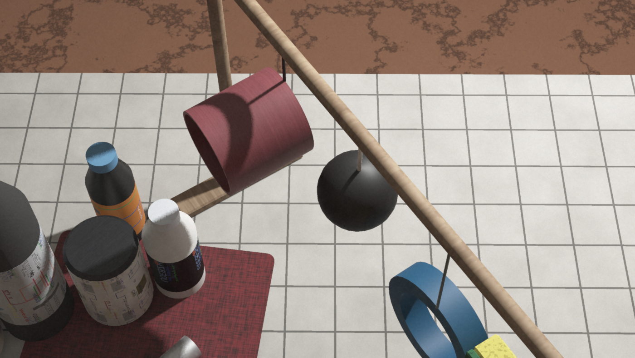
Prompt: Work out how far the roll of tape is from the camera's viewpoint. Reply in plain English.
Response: I'd estimate 74.6 centimetres.

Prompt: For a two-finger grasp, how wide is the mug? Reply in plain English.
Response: roughly 8.1 centimetres

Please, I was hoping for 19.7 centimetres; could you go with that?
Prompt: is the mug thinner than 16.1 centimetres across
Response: yes

